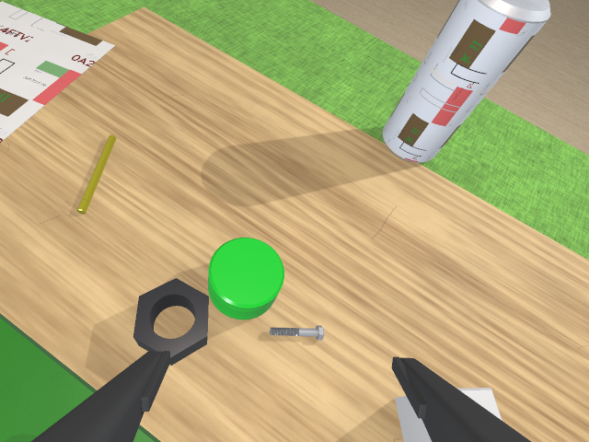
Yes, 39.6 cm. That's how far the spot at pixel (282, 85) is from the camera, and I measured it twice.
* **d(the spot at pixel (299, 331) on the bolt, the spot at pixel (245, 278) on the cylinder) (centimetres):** 5.4
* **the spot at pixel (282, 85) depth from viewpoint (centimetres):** 39.6
